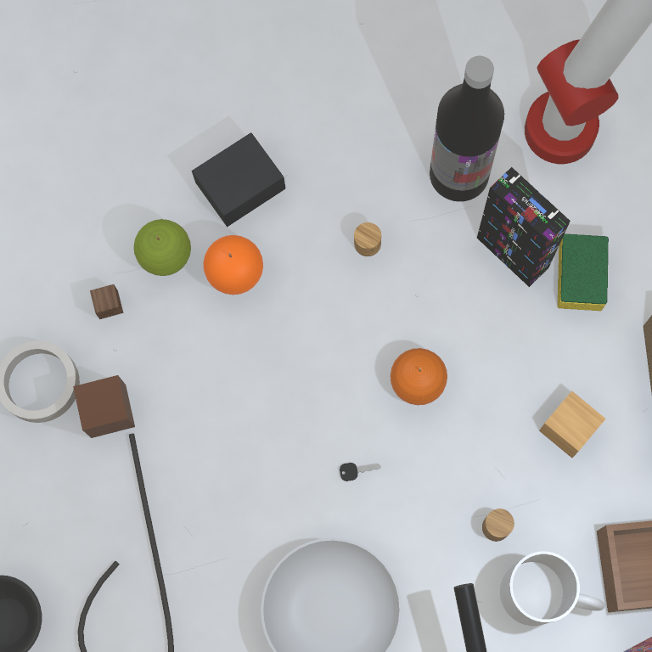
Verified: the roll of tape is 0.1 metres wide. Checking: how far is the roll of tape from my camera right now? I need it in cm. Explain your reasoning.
Actual size ~ 10.0 cm (your figure)
Endpoints: (8, 352), (66, 410)
Size in the image = sqrt((66 - 8)**2 + (410 - 352)**2) = 82 px
Focal length ~ 1330 px
Depth = focal length * actual size / size in the image = 1330 * 10.0 / 82 = 162.2 cm
